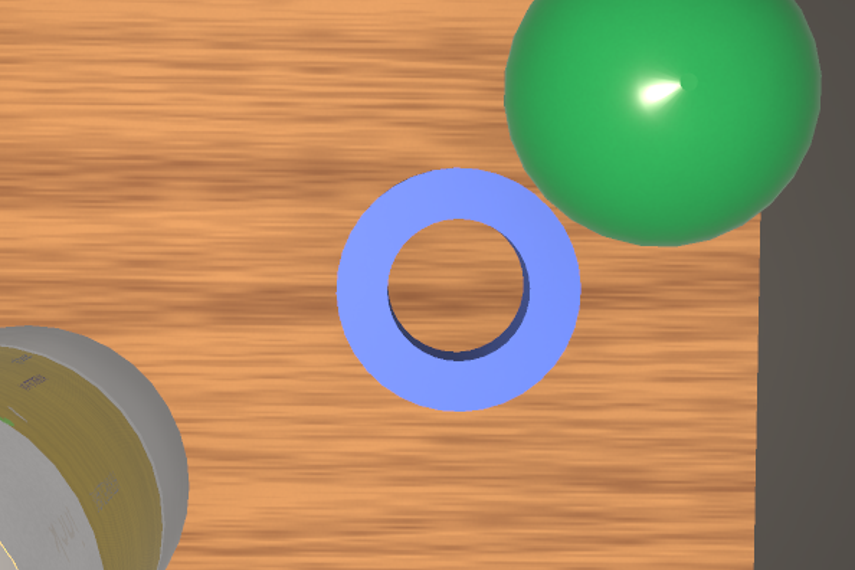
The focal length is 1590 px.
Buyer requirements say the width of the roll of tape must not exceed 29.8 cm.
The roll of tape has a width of 5.4 cm.
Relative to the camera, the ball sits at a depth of 30.6 cm.
